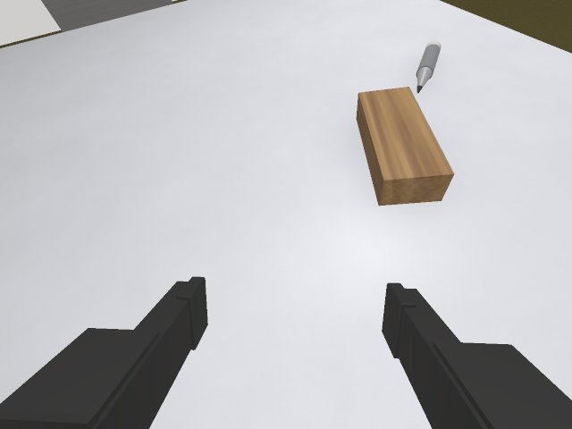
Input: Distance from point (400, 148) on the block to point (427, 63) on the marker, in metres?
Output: 0.133 metres.
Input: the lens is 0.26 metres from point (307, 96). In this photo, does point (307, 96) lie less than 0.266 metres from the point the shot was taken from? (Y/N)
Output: Y.
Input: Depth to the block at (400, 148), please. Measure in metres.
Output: 0.168 metres.
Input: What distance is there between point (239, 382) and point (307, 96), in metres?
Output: 0.235 metres.
